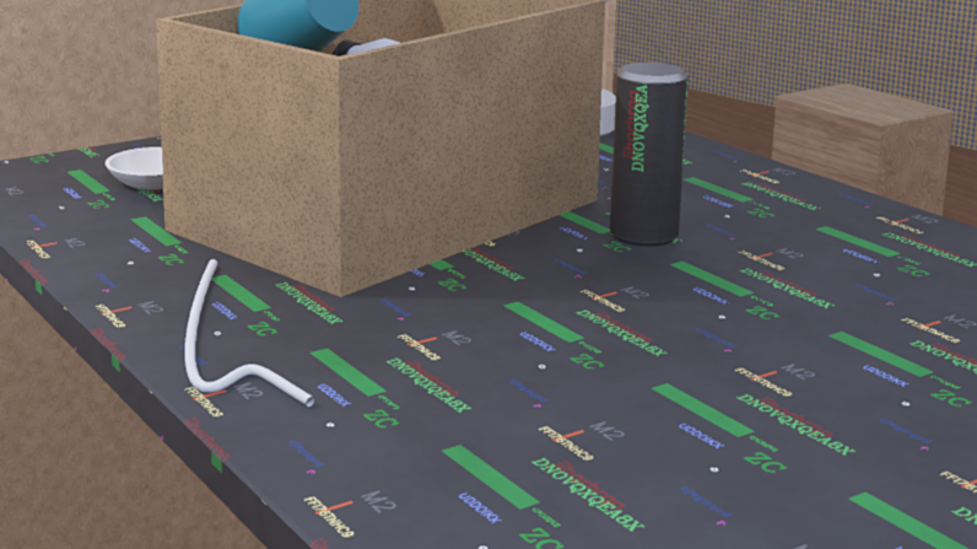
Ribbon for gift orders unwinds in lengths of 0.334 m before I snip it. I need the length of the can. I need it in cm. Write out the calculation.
Distance from the camera ~ 110.4 cm
Edges: (643, 246), (653, 63)
Size in pixels = sqrt((653 - 643)**2 + (246 - 63)**2) = 183 px
Focal length ~ 1460 px
Actual size = distance from the camera * size in pixels / focal length = 110.4 * 183 / 1460 = 13.8 cm
